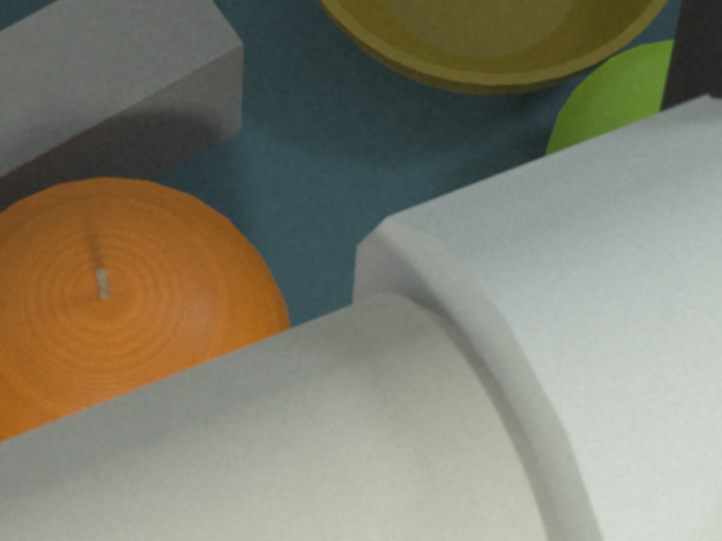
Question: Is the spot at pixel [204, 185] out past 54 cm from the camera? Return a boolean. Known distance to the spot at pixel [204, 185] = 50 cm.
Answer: False

